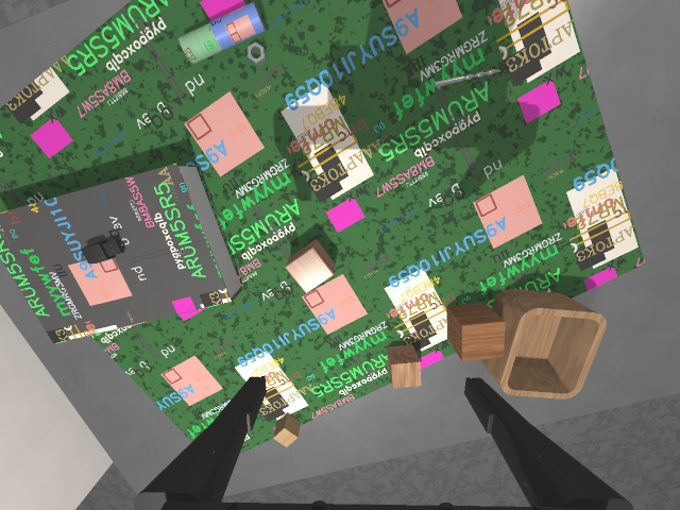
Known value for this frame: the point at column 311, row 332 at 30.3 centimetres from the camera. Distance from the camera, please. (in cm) 30.3 centimetres
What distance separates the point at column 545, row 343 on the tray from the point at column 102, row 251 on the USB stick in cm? 44.3 centimetres
